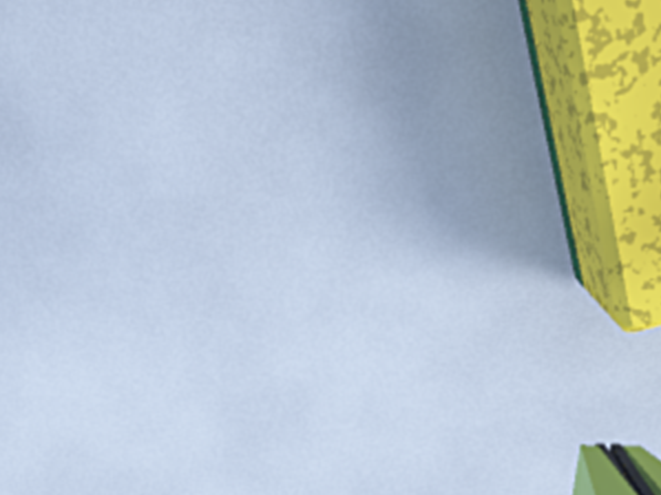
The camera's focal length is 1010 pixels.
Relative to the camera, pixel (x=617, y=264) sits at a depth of 18.3 centimeters.
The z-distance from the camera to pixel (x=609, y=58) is 17.2 centimeters.
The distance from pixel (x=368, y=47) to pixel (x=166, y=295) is 6.3 centimeters.
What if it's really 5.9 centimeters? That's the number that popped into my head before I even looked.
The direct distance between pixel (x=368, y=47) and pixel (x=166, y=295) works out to 6.3 centimeters.
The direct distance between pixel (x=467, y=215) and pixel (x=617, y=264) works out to 3.6 centimeters.
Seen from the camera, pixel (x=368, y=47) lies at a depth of 19.9 centimeters.
